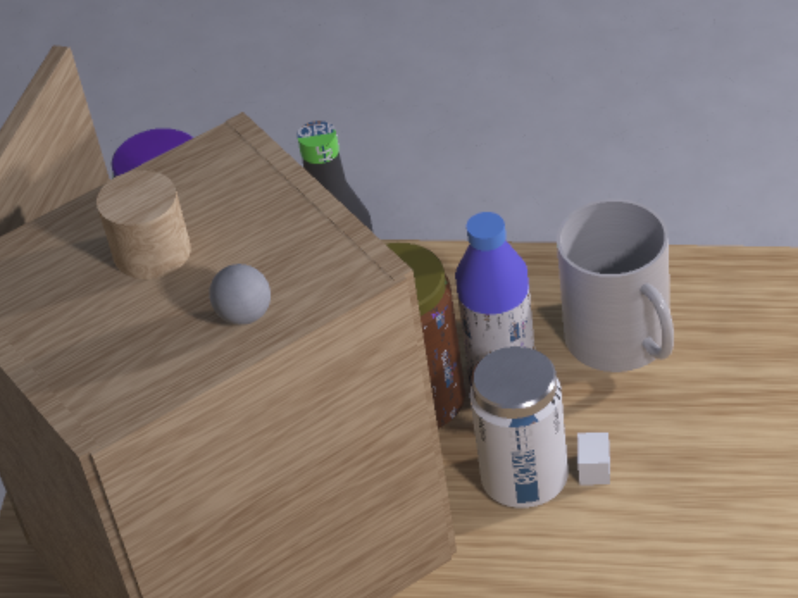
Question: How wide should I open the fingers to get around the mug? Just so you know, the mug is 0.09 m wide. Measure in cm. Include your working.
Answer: Physical size ≈ 9.0 cm (as stated)
There's nothing to calculate: the width is 9.0 cm.
